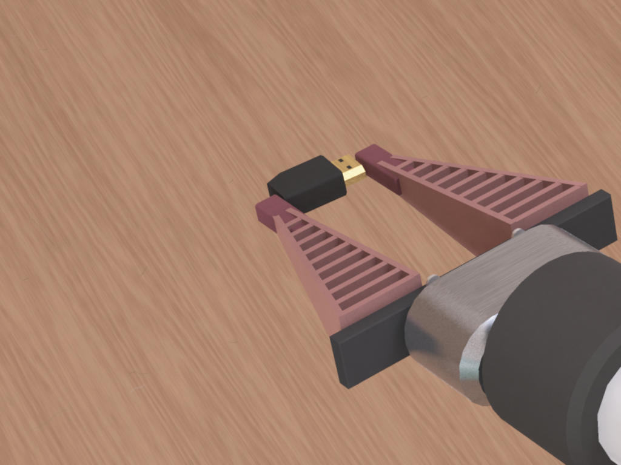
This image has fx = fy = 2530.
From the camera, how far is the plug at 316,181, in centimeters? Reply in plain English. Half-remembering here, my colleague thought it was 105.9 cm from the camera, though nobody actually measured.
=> That's 87.8 cm.
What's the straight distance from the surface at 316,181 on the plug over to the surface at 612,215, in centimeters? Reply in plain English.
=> They're about 10.8 cm apart.
